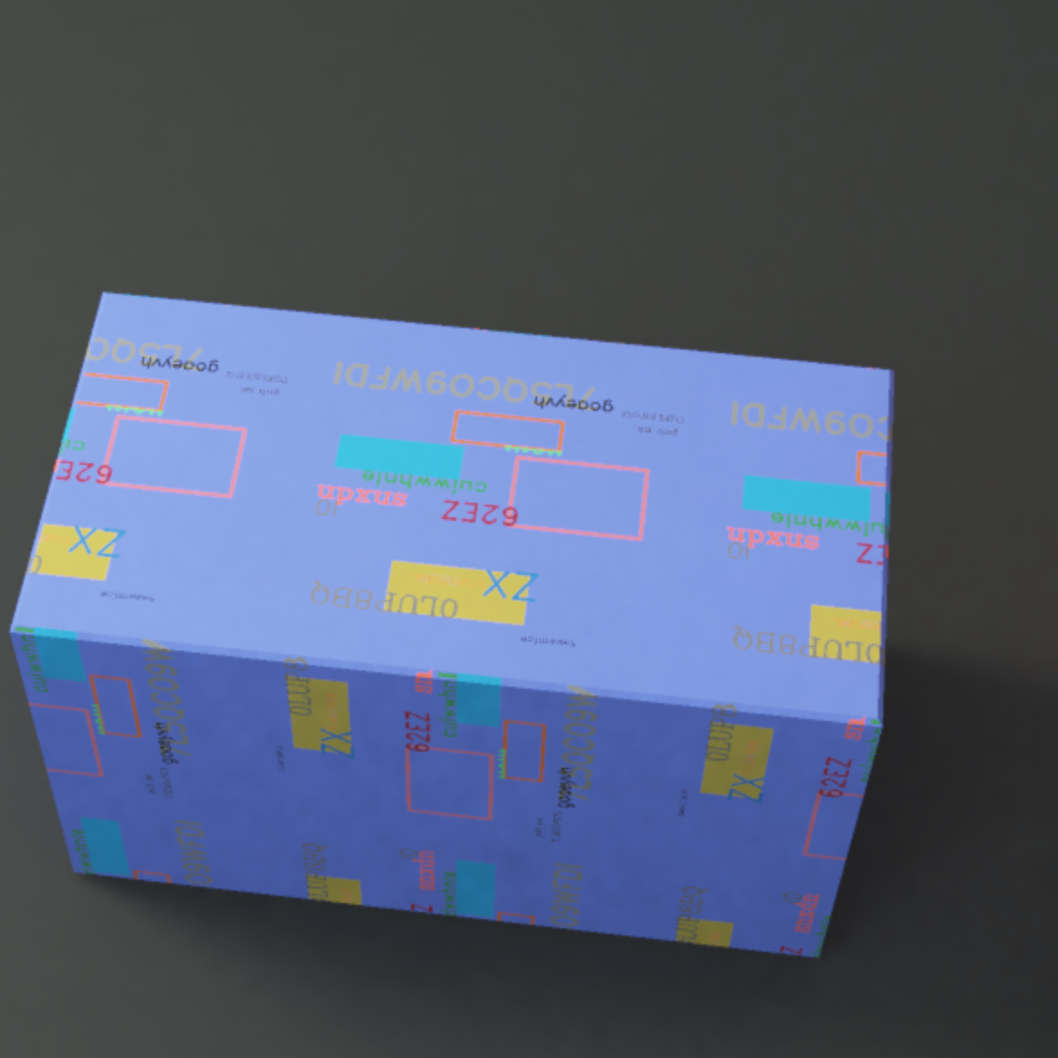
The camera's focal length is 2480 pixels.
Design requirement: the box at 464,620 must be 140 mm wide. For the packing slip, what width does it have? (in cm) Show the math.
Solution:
Depth ~ 34.5 cm
Opposite edges: (23, 580), (884, 666)
Apparent size = sqrt((884 - 23)**2 + (666 - 580)**2) = 865 px
Real size = depth * apparent size / focal length = 34.5 * 865 / 2480 = 12.0 cm
